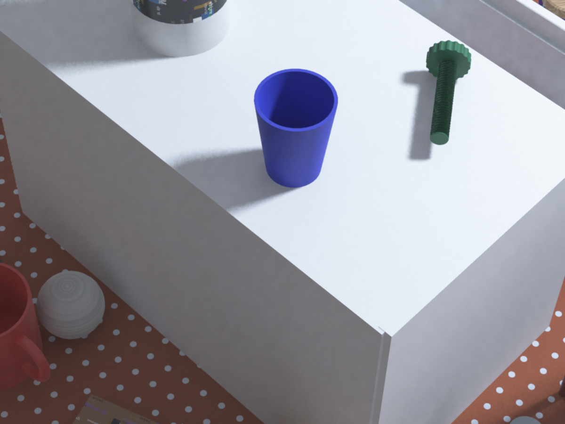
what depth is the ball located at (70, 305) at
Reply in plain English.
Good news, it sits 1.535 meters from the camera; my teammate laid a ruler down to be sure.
Relative to the camera, the ball located at (70, 305) sits at a depth of 1.535 meters.
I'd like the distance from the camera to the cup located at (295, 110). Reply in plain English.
The distance from the camera to the cup located at (295, 110) is 1.294 meters.
